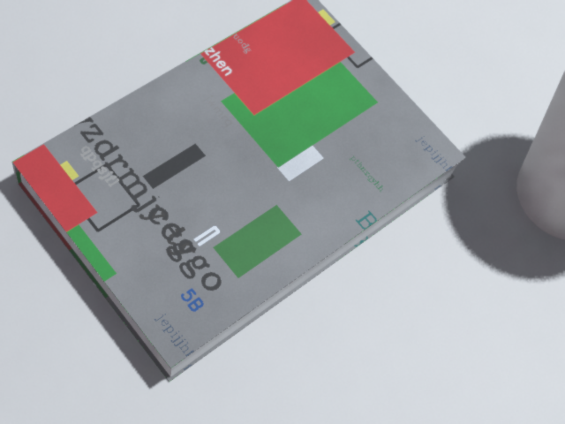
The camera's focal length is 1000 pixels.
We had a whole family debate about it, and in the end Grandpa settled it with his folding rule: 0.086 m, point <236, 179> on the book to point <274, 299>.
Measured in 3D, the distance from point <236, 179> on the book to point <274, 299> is 0.086 m.
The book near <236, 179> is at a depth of 0.688 m.
